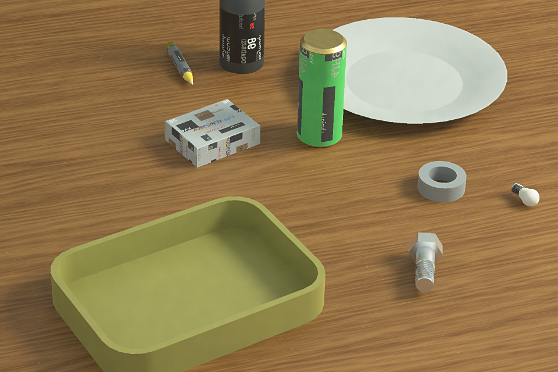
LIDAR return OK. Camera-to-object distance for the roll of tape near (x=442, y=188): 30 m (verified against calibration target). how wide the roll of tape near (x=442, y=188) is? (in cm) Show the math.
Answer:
30 m can't be right, so I'll go by the picture.
Distance from the camera ≈ 177.0 cm
Endpoints: (418, 179), (465, 183)
Span in the image = √((465 − 418)² + (183 − 179)²) = 47 px
Focal length ≈ 1590 px
Physical span = distance from the camera × span in the image / focal length = 177.0 × 47 / 1590 = 5.2 cm
